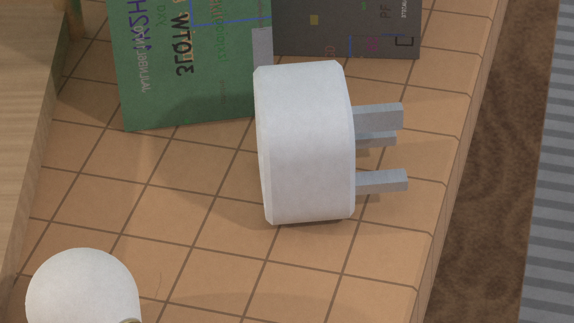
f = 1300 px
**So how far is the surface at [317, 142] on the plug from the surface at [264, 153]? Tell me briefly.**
~0.016 m

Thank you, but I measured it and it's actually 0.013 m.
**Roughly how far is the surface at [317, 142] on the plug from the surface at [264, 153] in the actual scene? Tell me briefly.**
Based on your figure, 0.013 m.

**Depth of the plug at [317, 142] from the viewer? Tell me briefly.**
That's 0.31 m.

